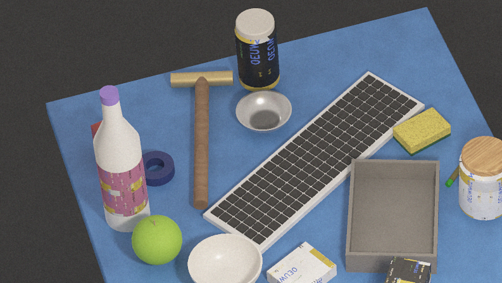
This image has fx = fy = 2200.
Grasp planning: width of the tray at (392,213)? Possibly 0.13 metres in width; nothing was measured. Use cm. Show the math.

Depth ~ 372.4 cm
Opposite edges: (348, 215), (438, 217)
Apparent span = sqrt((438 - 348)**2 + (217 - 215)**2) = 90 px
Physical span = depth * apparent span / focal length = 372.4 * 90 / 2200 = 15.2 cm
